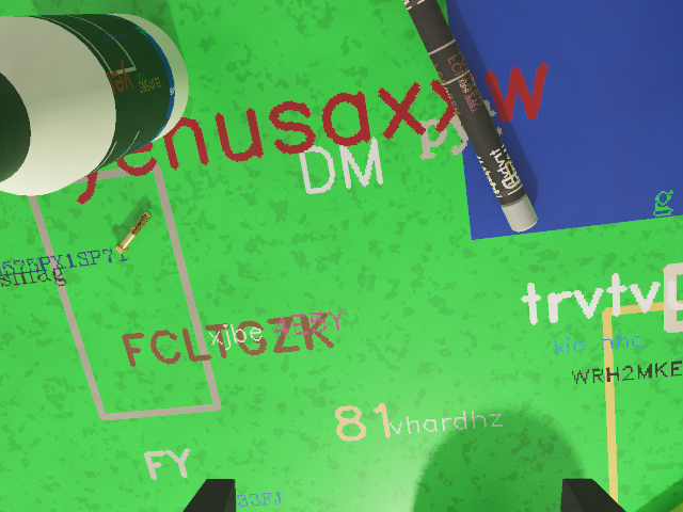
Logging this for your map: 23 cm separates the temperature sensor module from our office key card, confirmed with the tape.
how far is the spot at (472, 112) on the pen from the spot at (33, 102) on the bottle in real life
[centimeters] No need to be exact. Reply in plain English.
Approximately 13 cm.
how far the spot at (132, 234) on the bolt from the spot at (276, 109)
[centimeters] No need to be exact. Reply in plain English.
roughly 7 cm
